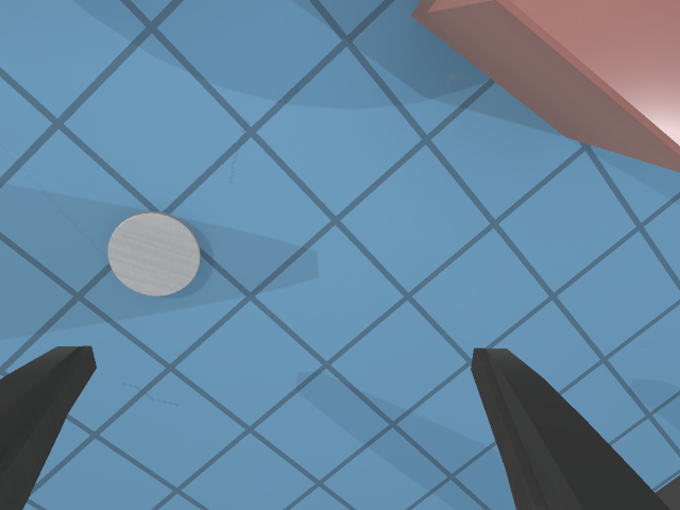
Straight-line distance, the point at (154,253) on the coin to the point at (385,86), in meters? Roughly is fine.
0.07 metres
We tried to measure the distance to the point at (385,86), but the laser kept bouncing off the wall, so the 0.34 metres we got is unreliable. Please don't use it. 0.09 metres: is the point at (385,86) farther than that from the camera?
Yep
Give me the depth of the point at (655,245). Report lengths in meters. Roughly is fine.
0.15 metres
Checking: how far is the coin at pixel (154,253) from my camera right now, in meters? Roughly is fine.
0.13 metres
